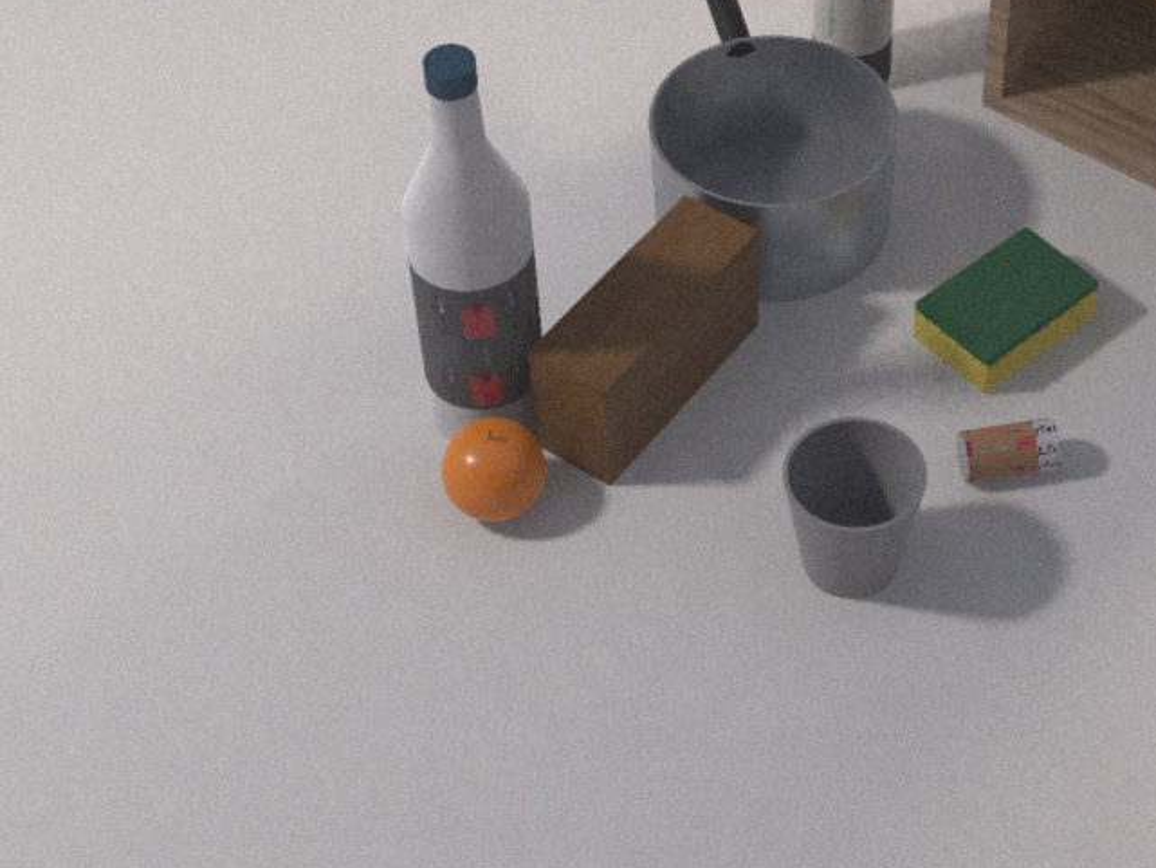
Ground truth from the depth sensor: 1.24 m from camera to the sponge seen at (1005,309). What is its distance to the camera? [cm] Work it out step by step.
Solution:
Distance from the camera = 124.0 cm (given)
There's nothing to calculate: the depth is 124.0 cm.
